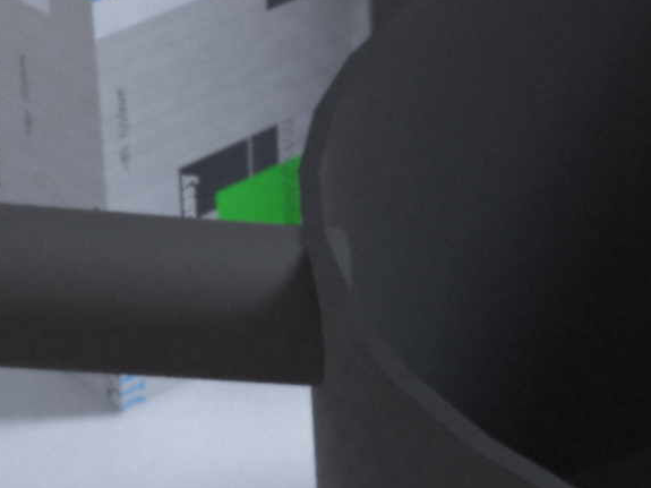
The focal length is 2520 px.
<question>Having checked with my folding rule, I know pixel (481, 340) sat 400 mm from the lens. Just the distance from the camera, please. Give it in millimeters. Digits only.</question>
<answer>400</answer>
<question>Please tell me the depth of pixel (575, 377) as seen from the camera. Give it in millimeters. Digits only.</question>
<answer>420</answer>
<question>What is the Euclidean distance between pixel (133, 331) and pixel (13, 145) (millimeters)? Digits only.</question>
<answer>154</answer>
